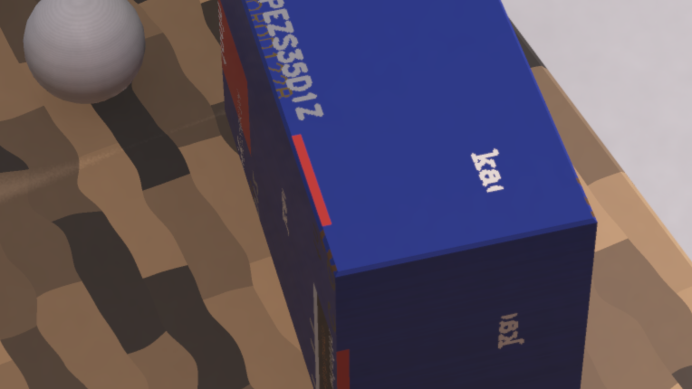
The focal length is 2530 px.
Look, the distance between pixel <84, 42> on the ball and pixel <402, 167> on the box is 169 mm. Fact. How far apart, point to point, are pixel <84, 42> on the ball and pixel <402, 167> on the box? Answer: 169 mm
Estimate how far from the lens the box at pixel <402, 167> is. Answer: approximately 767 mm
